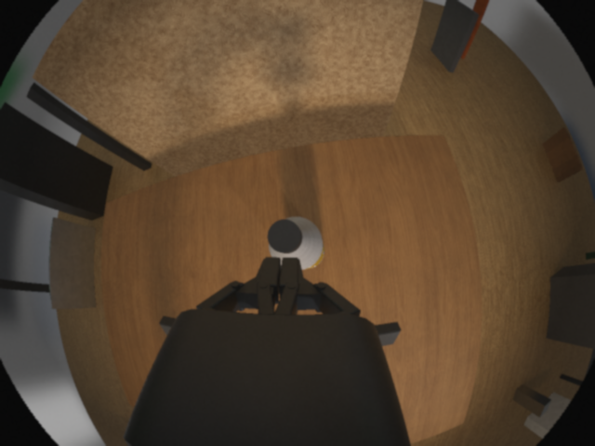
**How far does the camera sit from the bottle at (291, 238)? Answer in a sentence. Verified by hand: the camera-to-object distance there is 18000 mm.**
Roughly 176 mm. The 18000 mm figure must have the wrong number or unit.

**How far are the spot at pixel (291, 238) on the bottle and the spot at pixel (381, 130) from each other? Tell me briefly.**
Around 845 mm, point to point.

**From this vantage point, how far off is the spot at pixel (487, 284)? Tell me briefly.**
Around 843 mm.

